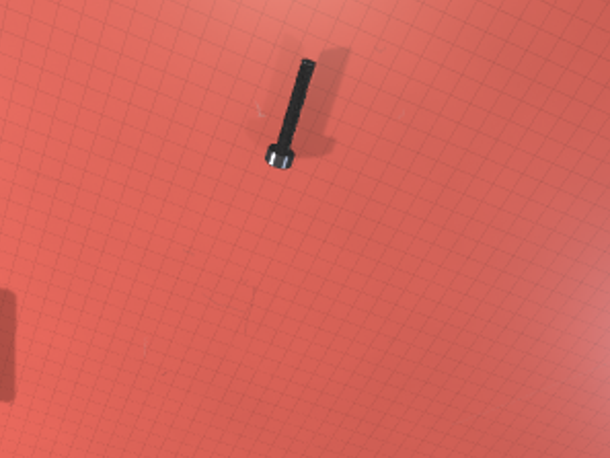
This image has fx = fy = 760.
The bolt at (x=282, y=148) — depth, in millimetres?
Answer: 304
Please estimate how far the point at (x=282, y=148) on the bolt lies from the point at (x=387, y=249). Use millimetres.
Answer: 69
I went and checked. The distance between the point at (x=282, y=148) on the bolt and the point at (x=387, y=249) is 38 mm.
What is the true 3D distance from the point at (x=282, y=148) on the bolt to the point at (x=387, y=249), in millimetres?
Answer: 38
